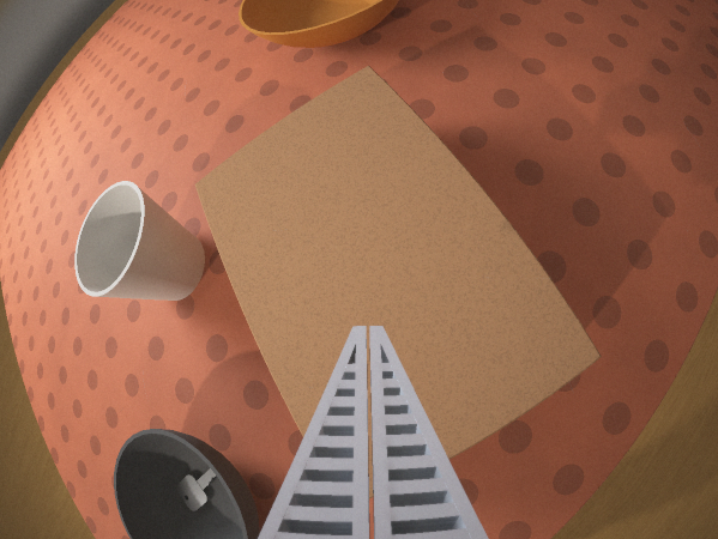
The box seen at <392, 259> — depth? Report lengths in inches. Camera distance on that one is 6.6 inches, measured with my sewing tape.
Based on your figure, 6.6 inches.
